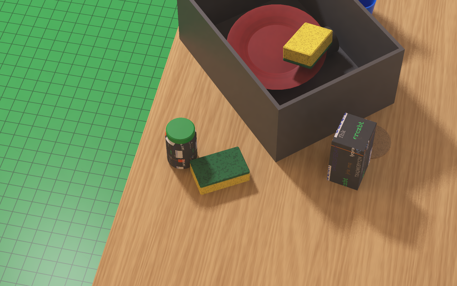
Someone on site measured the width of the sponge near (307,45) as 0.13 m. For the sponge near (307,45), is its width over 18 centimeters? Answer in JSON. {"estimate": false}
